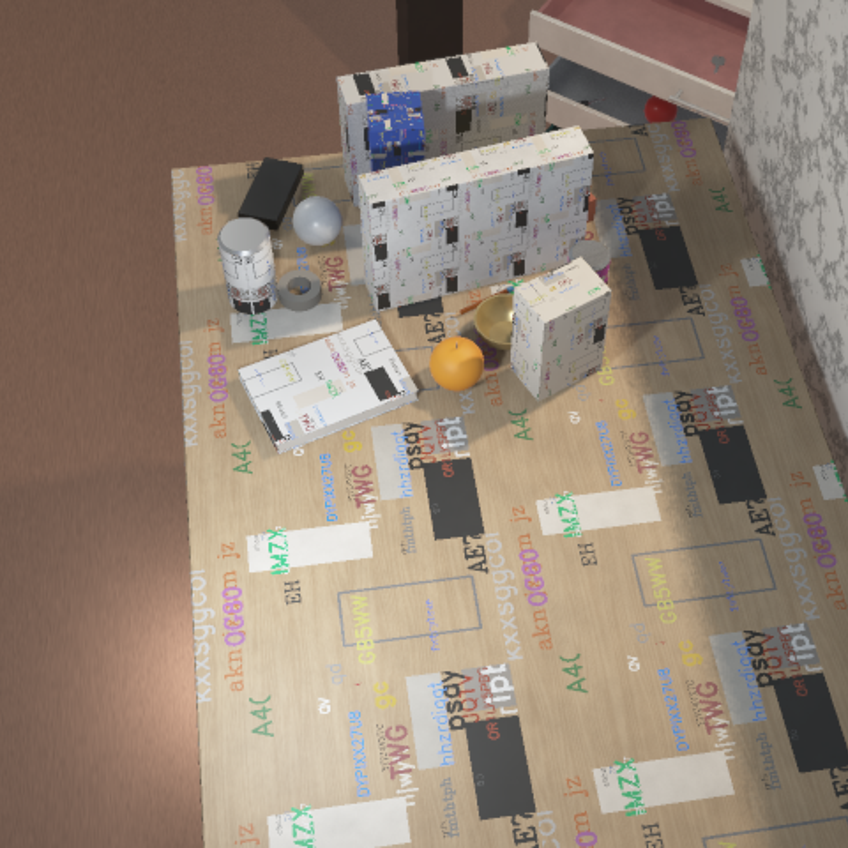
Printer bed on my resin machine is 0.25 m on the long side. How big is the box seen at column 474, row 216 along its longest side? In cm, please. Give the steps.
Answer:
Depth ~ 189.0 cm
Edges: (362, 244), (588, 193)
Size in pixels = sqrt((588 - 362)**2 + (244 - 193)**2) = 232 px
Focal length ~ 1480 px
Physical size = depth * size in pixels / focal length = 189.0 * 232 / 1480 = 29.6 cm
